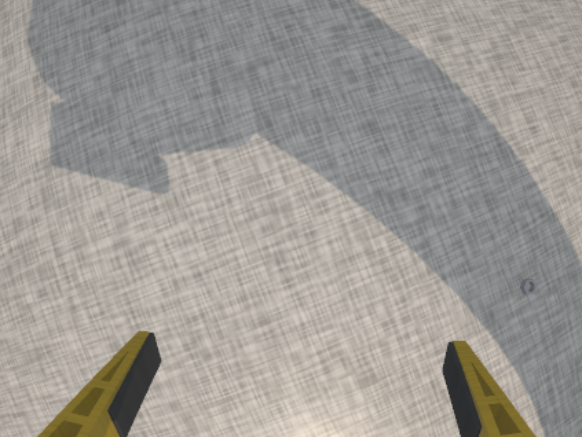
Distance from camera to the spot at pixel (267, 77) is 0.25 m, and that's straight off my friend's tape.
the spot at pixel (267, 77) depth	0.25 m
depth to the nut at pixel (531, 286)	0.244 m
